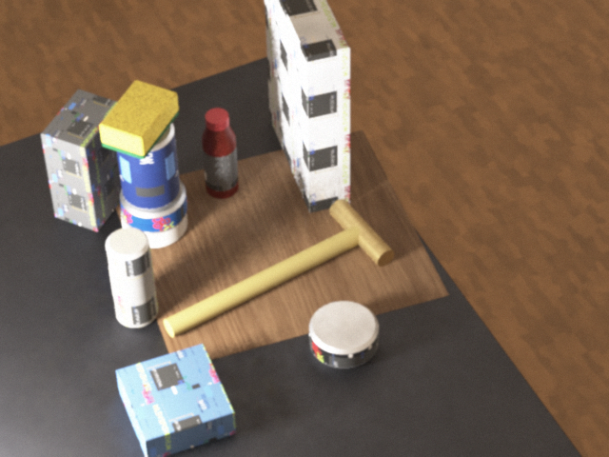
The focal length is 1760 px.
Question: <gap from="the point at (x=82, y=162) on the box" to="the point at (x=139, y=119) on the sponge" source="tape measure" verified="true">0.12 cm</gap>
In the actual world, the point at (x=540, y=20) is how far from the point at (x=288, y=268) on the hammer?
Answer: 1.62 meters

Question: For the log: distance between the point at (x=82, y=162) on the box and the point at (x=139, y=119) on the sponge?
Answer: I think there's been a mix-up: it looks like 0.12 meters, not 0.12 cm.

